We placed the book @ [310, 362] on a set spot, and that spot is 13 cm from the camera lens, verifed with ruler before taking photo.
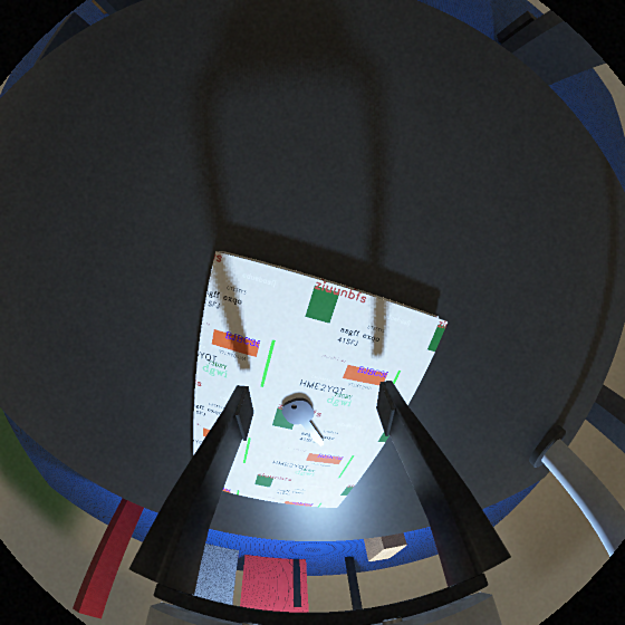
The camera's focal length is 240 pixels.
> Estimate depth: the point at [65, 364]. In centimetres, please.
~13.5 cm.
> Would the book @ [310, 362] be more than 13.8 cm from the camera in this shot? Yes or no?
No.
